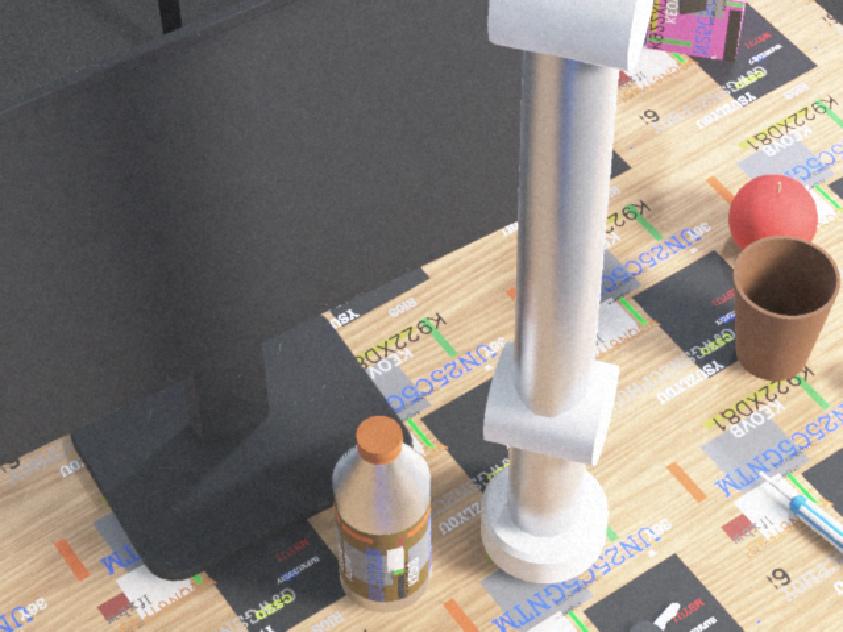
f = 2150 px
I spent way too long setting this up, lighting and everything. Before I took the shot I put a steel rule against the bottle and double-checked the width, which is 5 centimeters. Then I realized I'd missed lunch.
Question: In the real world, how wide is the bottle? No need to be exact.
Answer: 5 centimeters

